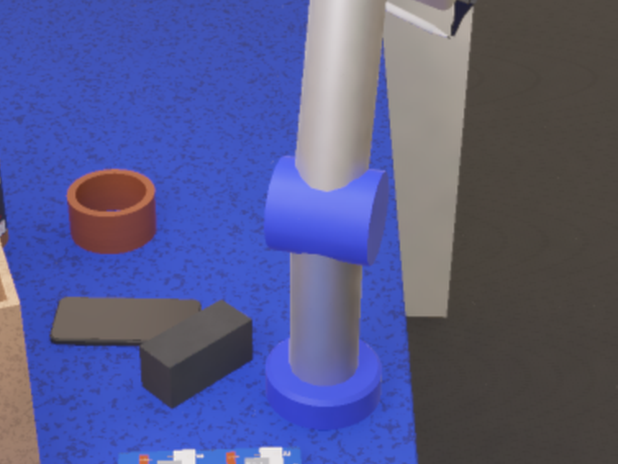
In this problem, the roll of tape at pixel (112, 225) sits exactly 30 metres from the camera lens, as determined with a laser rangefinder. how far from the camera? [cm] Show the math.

30 metres can't be right, so I'll go by the picture.
Actual span ≈ 8.9 cm
Opposite edges: (69, 214), (155, 209)
Span in the image = √((155 − 69)² + (214 − 209)²) = 86 px
Focal length ≈ 1320 px
Depth = focal length × actual span / span in the image = 1320 × 8.9 / 86 = 136.6 cm
